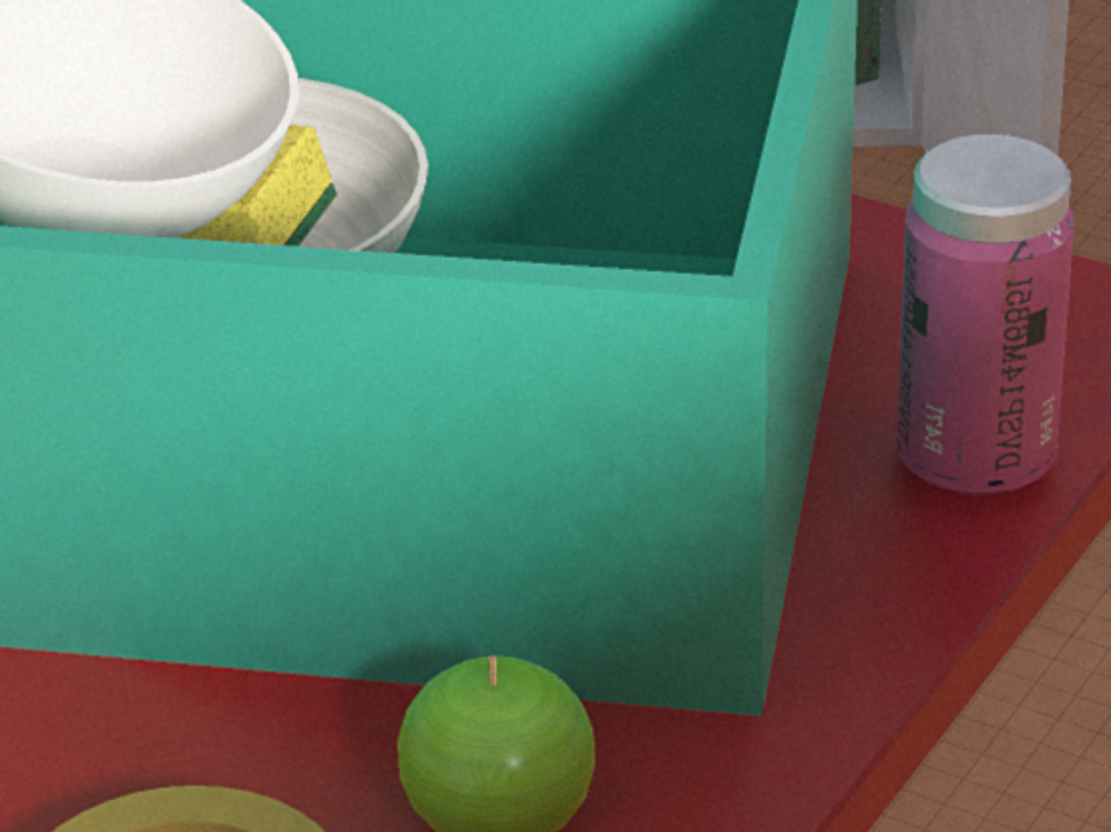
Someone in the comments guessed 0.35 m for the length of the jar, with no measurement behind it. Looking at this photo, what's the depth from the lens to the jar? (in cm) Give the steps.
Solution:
Physical size: about 13.4 cm
Edges: (970, 495), (996, 134)
Size in the image = sqrt((996 - 970)^2 + (495 - 134)^2) = 362 px
Focal length: about 3450 px
Distance from the camera = focal length * physical size / size in the image = 3450 * 13.4 / 362 = 127.7 cm
